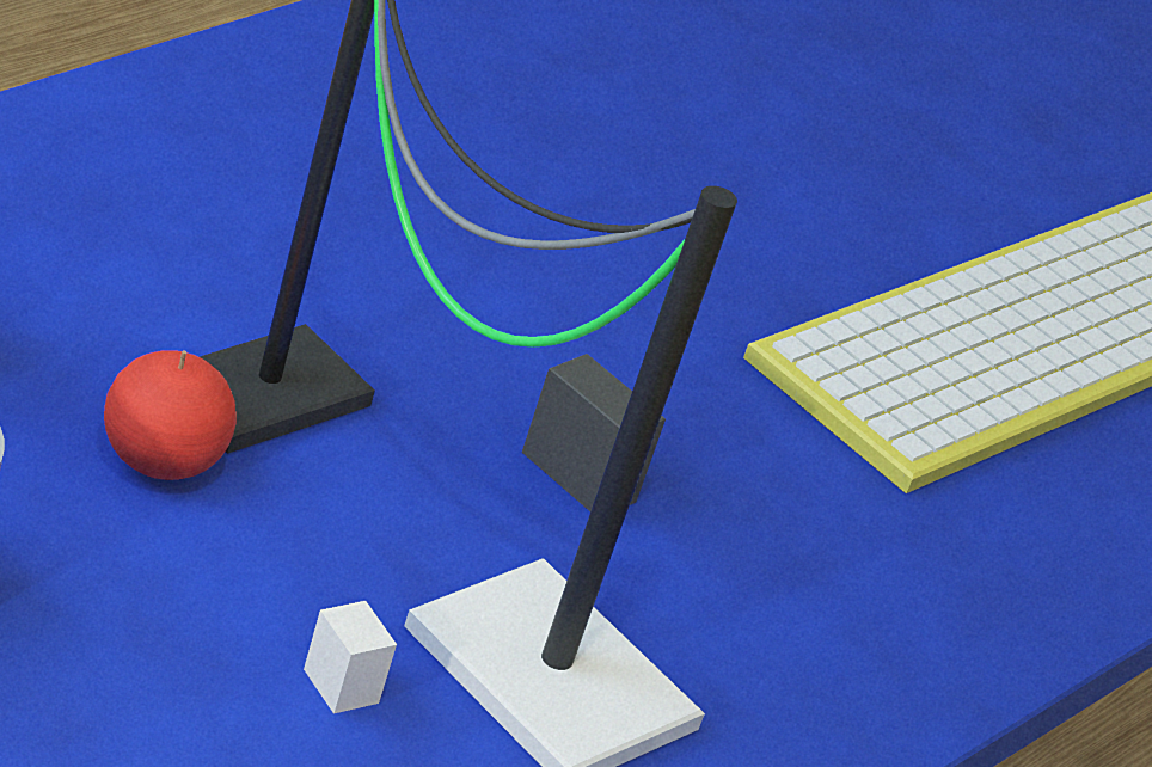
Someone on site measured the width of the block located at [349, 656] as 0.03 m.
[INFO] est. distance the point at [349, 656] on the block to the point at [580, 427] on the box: 0.18 m
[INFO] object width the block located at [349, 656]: 0.03 m
